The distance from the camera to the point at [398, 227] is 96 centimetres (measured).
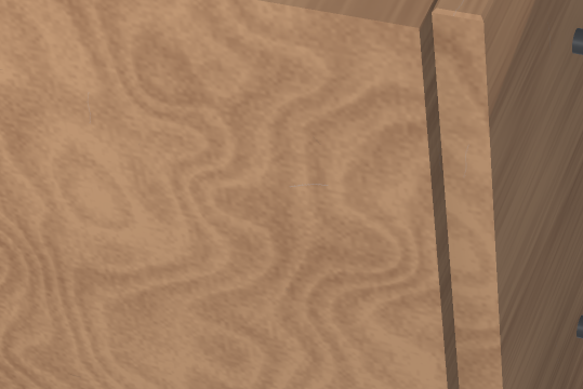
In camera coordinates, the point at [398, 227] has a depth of 96 centimetres.
